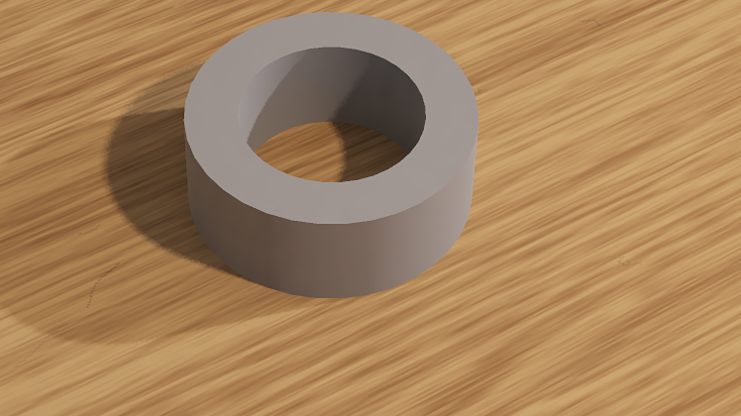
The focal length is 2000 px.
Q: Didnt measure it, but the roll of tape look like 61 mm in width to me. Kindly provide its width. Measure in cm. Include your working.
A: Depth ≈ 33.4 cm
Opposite edges: (186, 155), (475, 155)
Size in the image = 475 - 186 = 289 px
Real size = depth · size in the image / focal length = 33.4 · 289 / 2000 = 4.8 cm
